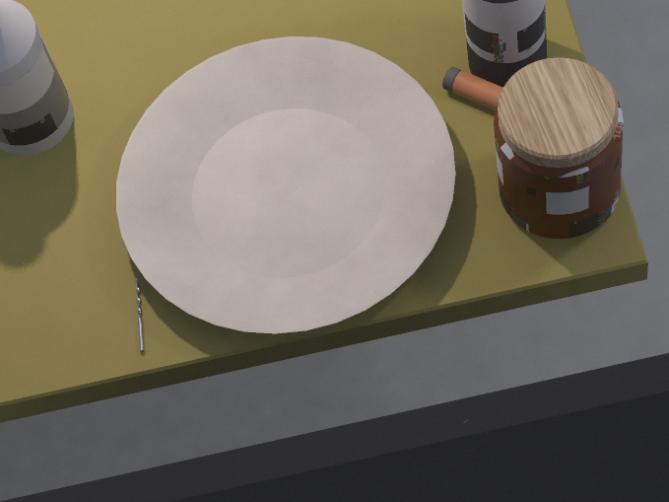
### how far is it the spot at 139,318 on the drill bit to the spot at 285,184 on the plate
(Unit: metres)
Approximately 0.15 m.

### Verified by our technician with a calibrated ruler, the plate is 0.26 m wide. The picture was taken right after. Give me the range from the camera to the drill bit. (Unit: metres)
It's 1.36 m away.

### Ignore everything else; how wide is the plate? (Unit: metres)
Using the given value, 0.26 m.

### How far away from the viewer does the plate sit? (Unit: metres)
The camera is 1.4 m from the plate.

